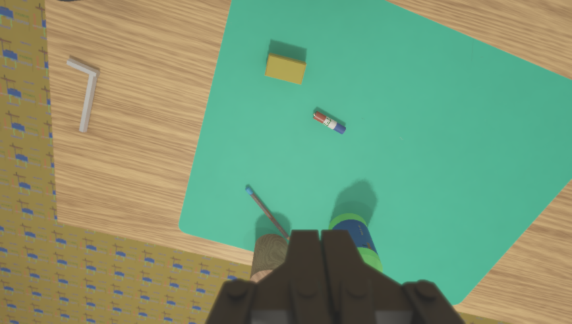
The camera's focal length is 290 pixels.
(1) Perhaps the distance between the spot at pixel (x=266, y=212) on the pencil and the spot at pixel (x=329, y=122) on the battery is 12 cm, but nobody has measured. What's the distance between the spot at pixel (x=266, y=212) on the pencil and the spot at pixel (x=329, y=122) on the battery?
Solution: As the crow flies, the spot at pixel (x=266, y=212) on the pencil to the spot at pixel (x=329, y=122) on the battery is 16.1 cm.
